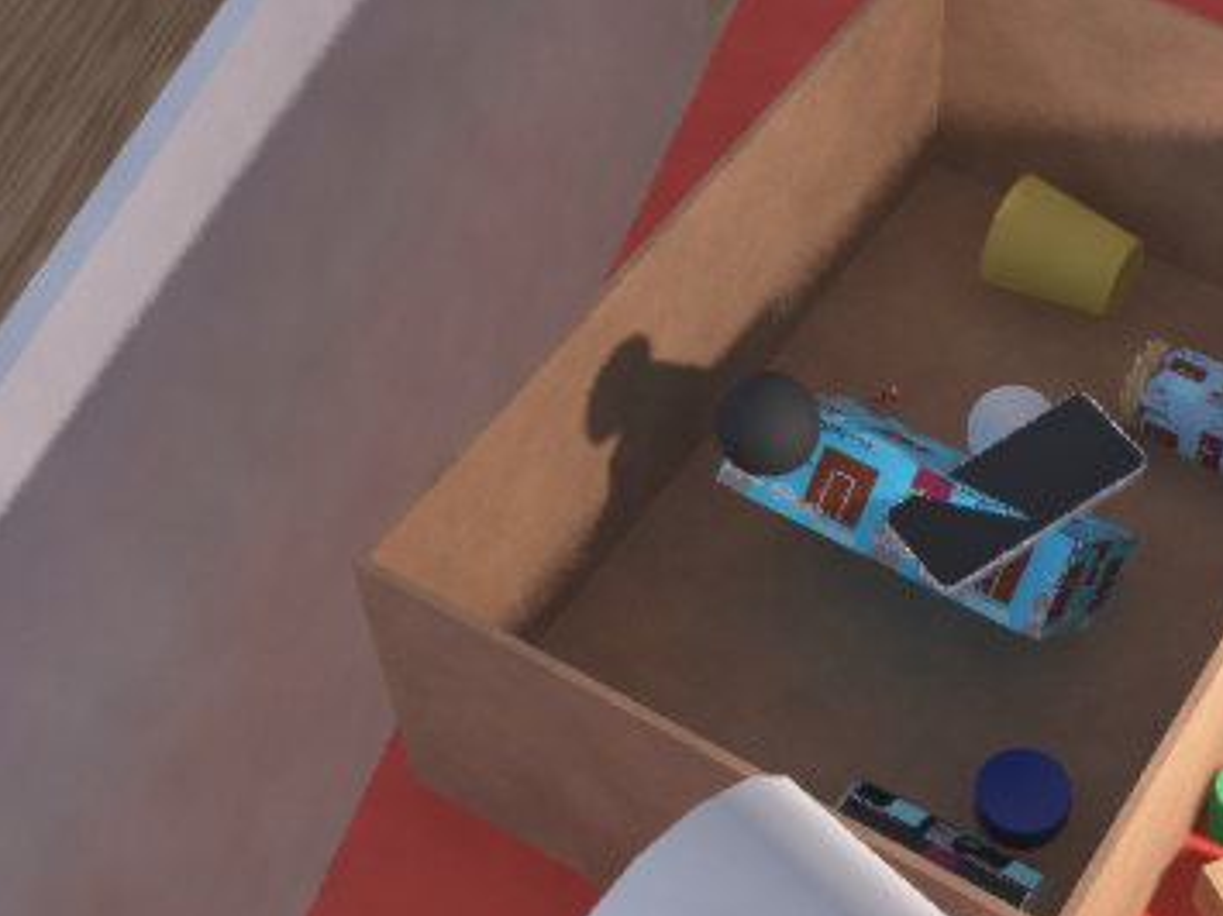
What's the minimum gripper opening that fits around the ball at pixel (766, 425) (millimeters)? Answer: 56
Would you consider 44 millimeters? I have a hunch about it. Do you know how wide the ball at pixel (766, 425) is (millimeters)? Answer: 56
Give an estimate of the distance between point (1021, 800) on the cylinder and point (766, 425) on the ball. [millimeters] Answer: 262
